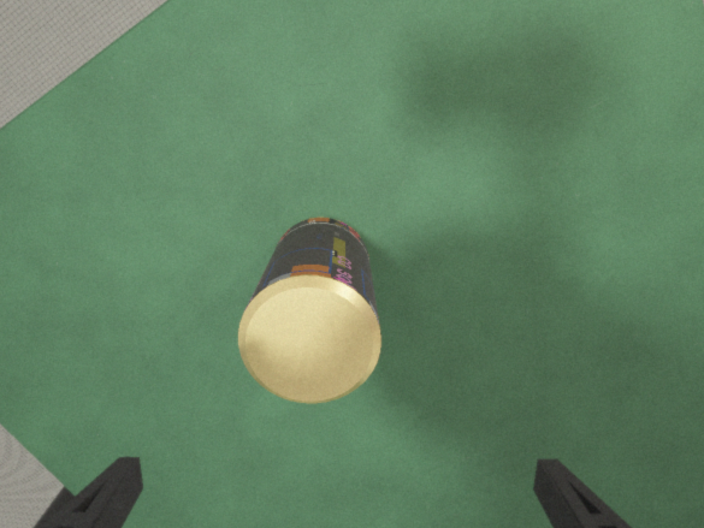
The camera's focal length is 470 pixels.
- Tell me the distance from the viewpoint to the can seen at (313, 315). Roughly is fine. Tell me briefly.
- 21 centimetres.
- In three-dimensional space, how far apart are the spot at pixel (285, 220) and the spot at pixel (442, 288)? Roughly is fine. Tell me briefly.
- approx 12 centimetres
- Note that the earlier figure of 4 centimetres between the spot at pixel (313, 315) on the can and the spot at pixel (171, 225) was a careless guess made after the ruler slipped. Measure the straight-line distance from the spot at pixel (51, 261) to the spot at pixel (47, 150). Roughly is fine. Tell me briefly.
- The distance is about 8 centimetres.
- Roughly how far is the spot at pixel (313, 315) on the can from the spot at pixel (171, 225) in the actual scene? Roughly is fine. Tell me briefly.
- roughly 16 centimetres
